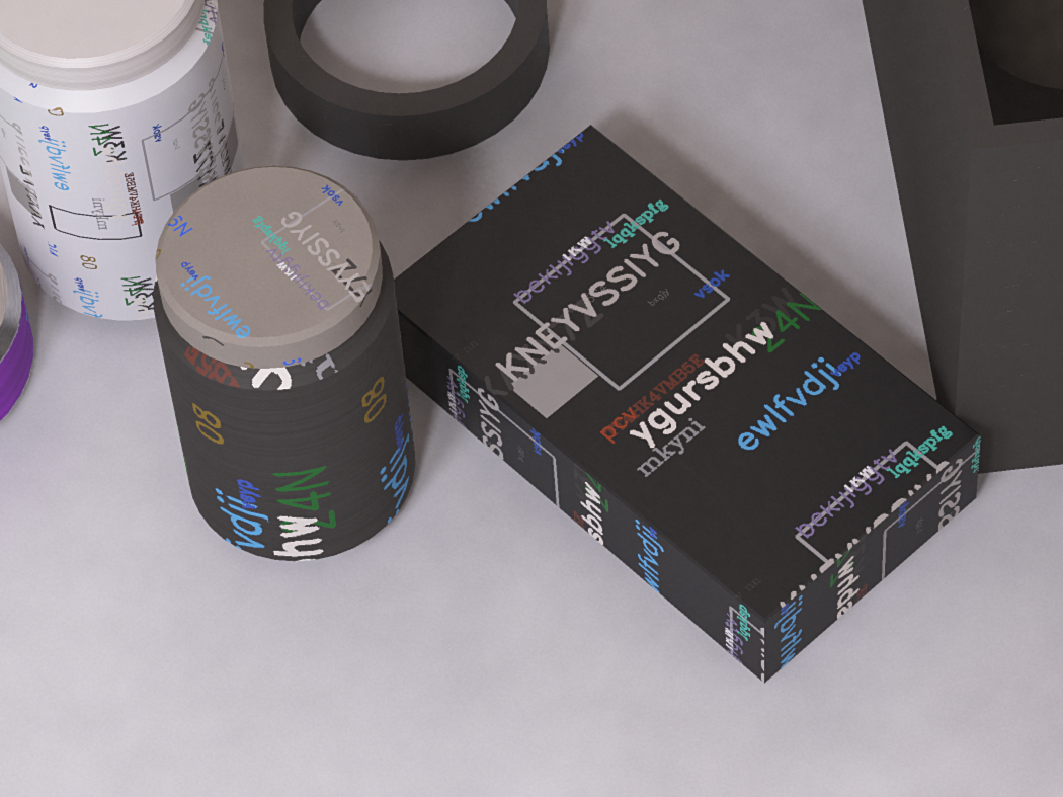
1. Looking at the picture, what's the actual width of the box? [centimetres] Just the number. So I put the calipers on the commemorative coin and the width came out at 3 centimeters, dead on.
10
